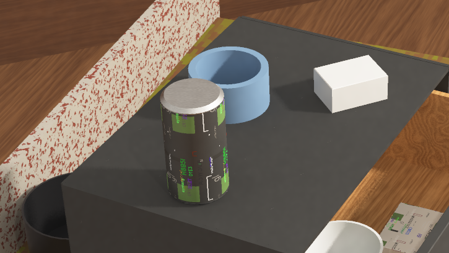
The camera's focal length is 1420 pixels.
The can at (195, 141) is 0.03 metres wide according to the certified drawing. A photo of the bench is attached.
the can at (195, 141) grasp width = 0.03 metres
